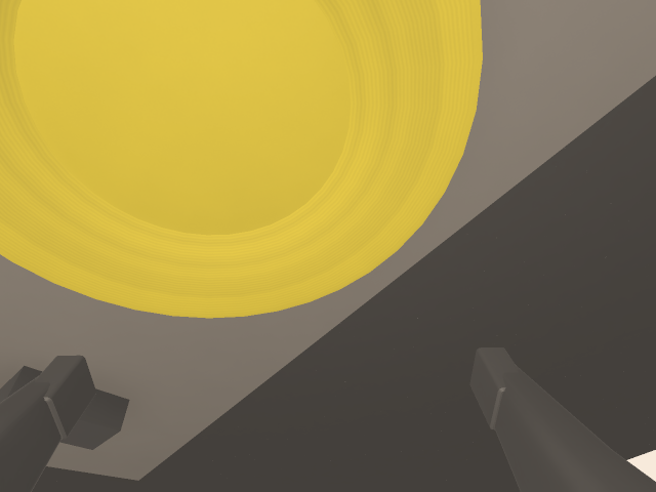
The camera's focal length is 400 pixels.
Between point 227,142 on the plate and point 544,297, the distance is 196.6cm.
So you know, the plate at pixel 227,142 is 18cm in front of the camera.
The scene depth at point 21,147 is 16.9cm.
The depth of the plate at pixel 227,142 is 18cm.
